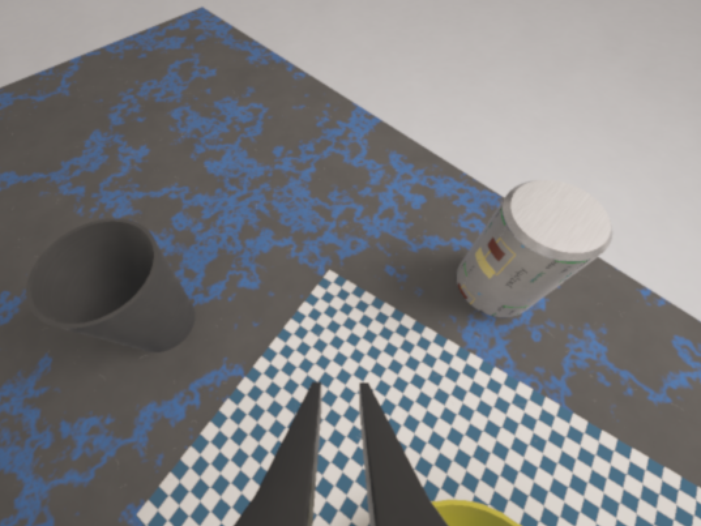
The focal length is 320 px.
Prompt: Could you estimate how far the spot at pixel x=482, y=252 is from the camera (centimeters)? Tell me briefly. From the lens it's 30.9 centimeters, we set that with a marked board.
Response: Seen from the camera, the spot at pixel x=482, y=252 lies at a depth of 30.9 centimeters.

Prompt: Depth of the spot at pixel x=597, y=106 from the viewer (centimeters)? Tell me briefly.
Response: The distance from the camera to the spot at pixel x=597, y=106 is 212.6 centimeters.

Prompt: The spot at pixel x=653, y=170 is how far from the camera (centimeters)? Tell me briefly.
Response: The spot at pixel x=653, y=170 sits 185.1 centimeters from the camera.

